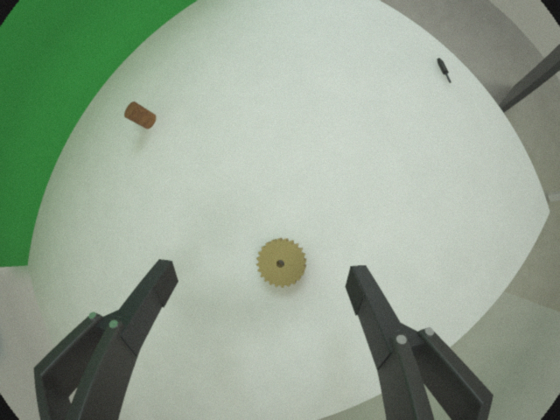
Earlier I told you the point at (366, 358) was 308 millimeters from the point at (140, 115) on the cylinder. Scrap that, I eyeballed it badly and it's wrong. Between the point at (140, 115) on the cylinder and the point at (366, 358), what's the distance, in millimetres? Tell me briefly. It comes to 425 millimeters.
